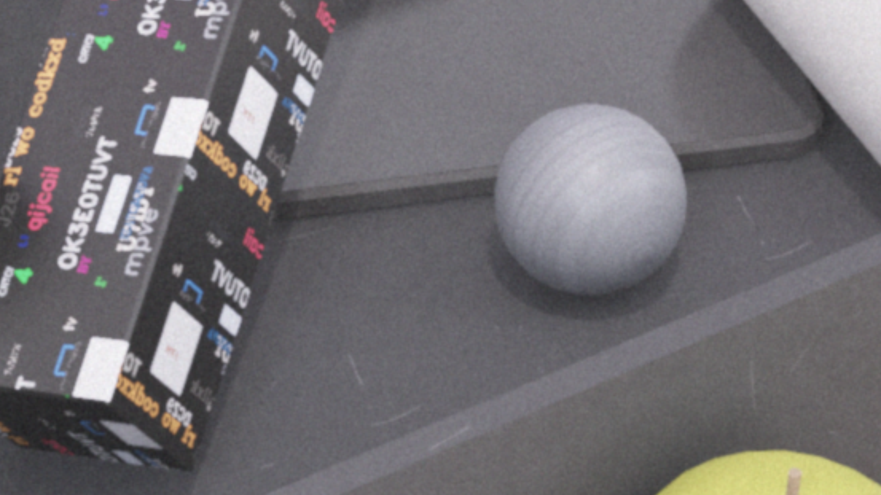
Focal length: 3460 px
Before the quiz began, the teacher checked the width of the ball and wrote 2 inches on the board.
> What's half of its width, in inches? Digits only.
1
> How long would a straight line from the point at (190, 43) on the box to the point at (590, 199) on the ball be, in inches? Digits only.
4.6
